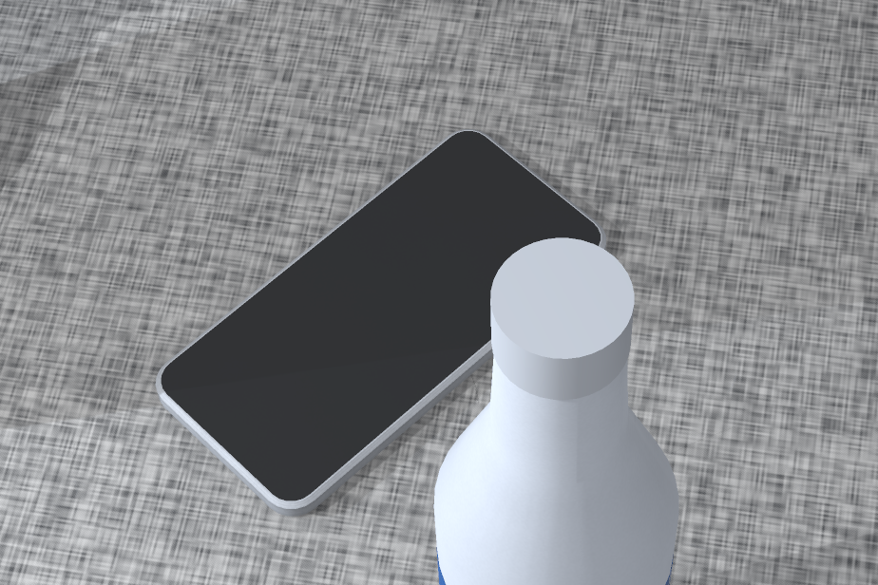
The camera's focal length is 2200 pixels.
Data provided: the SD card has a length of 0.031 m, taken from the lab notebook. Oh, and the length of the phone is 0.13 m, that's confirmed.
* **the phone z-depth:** 0.631 m
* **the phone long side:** 0.13 m
